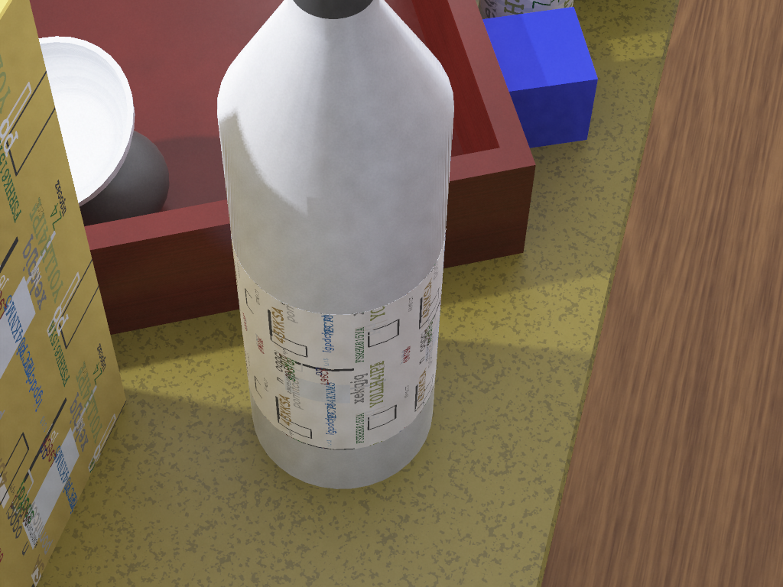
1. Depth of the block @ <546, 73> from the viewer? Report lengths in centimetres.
about 87.2 centimetres
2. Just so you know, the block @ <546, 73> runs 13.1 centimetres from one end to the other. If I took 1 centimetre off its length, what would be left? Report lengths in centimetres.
12.1 centimetres
